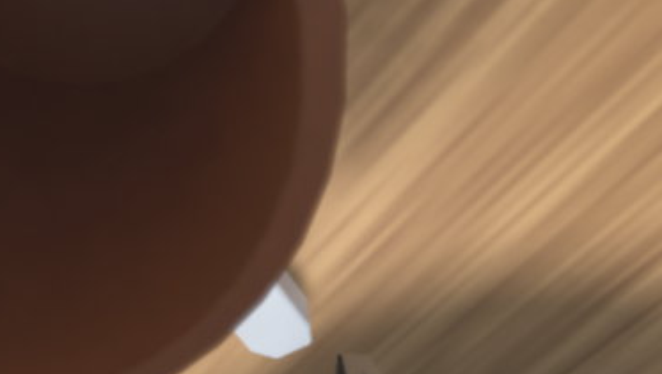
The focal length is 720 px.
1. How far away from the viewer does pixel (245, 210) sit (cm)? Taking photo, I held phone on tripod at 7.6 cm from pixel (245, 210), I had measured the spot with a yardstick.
7.6 cm
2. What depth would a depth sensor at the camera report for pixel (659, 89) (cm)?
~17.2 cm
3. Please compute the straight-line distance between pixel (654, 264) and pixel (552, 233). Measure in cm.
~2.9 cm
